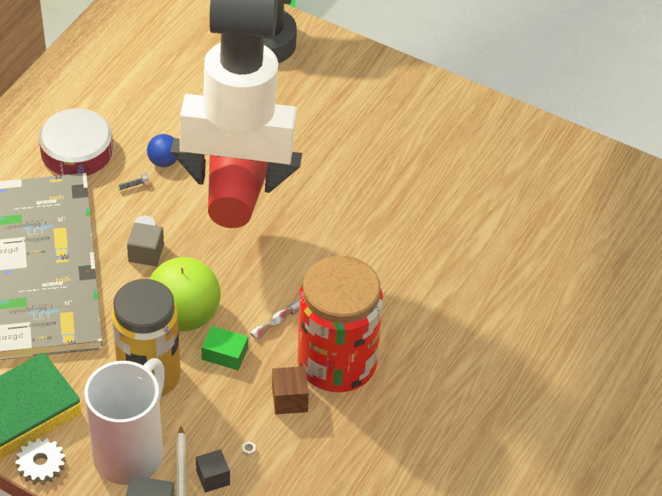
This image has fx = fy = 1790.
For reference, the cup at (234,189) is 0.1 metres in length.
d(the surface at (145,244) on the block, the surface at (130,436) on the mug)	0.39 metres
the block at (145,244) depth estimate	2.62 metres
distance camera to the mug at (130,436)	2.32 metres
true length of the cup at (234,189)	0.1 metres
